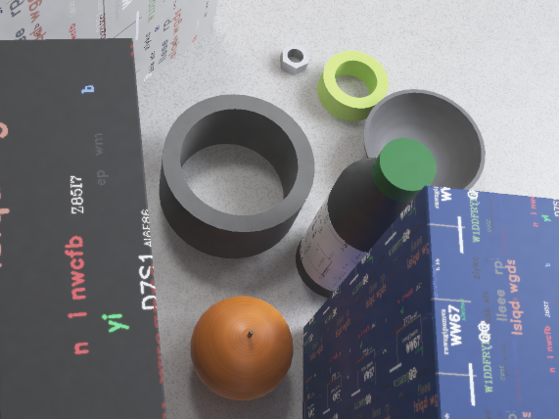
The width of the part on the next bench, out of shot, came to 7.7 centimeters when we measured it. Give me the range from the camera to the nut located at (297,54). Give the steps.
True size ~ 2.1 cm
Edges: (280, 59), (307, 59)
Size in the image = 307 - 280 = 27 px
Focal length ~ 760 px
Depth = focal length * true size / size in the image = 760 * 2.1 / 27 = 59.1 cm
